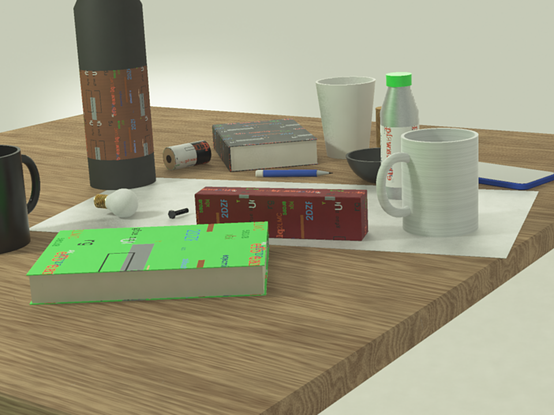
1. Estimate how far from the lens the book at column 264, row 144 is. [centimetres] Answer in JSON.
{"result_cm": 144.4}
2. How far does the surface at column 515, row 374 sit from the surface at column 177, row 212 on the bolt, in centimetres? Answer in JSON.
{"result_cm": 198.5}
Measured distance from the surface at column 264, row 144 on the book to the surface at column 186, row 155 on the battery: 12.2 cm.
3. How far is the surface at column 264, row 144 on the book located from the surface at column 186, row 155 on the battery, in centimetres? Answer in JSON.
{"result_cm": 12.2}
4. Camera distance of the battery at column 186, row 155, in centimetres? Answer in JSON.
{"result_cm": 160.7}
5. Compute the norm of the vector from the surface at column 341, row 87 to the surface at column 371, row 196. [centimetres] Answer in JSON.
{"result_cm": 26}
